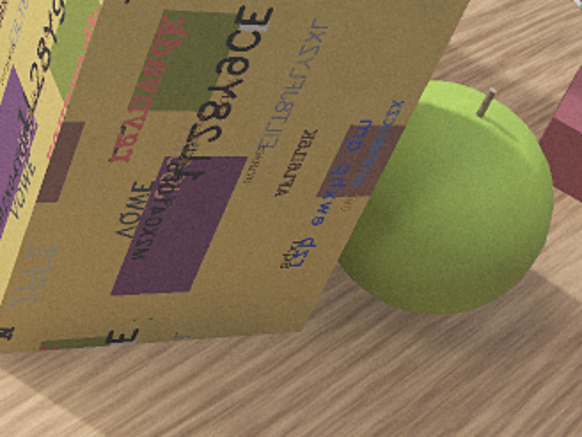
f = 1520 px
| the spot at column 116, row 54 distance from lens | 36.2 centimetres. |
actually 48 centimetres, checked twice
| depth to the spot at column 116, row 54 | 48 centimetres. |
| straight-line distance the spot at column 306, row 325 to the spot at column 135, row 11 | 20.4 centimetres. |
